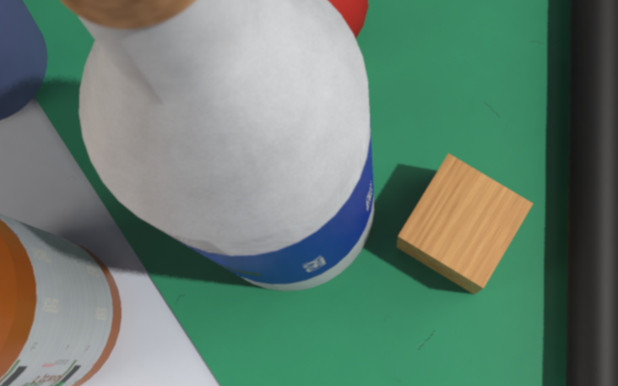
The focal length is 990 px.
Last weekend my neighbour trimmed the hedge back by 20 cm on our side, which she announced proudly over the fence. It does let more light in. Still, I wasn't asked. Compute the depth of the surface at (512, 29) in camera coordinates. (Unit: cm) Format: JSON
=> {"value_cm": 45.1}
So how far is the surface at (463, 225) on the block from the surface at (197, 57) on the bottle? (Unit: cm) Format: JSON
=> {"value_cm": 23.2}
